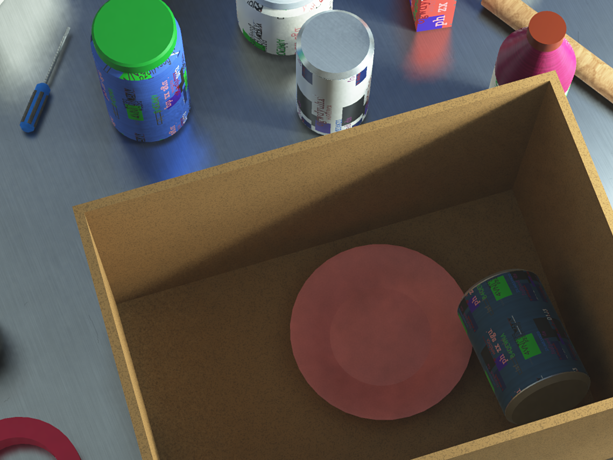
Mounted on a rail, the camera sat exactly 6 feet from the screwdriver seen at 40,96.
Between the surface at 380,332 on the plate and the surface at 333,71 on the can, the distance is 1 foot.
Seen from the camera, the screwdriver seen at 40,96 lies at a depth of 6 feet.
